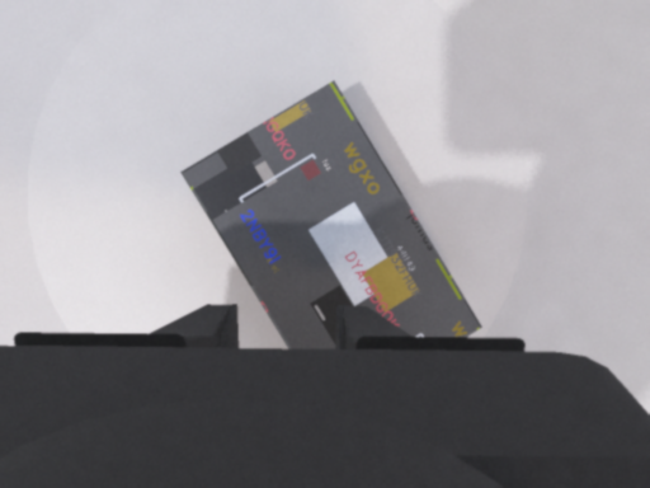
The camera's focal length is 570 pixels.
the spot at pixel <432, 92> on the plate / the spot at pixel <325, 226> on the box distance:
60 millimeters.
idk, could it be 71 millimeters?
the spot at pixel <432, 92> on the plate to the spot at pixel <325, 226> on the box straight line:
60 millimeters.
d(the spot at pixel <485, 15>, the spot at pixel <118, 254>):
135 millimeters.
